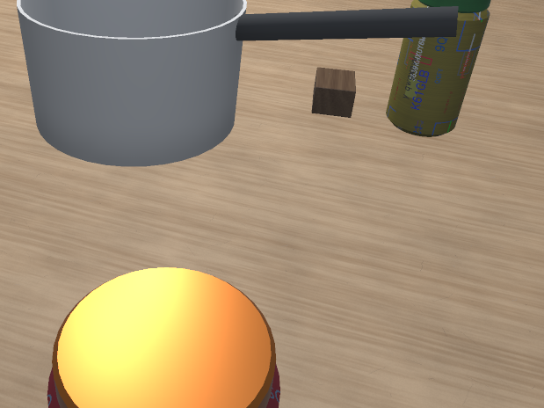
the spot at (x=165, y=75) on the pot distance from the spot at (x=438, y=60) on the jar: 244 mm
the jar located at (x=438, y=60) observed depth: 508 mm
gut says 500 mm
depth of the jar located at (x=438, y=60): 508 mm
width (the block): 40 mm
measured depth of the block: 571 mm
